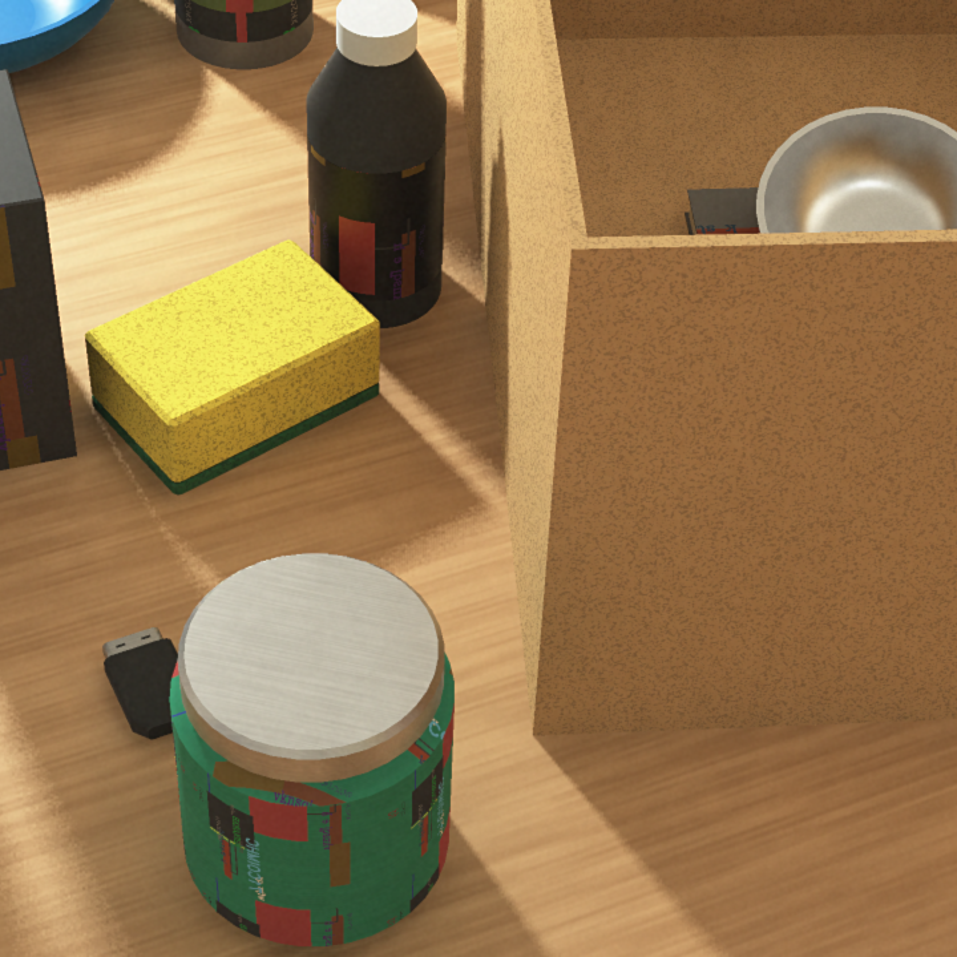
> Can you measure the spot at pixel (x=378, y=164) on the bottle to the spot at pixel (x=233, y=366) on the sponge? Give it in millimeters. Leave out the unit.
94
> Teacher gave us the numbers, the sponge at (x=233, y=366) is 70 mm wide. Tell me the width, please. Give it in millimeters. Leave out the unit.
70
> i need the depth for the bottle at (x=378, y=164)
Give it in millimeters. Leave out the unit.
902
